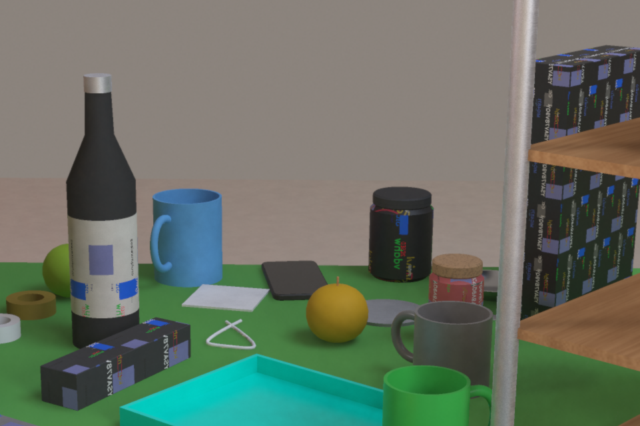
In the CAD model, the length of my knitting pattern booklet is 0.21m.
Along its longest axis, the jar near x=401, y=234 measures 0.12m.
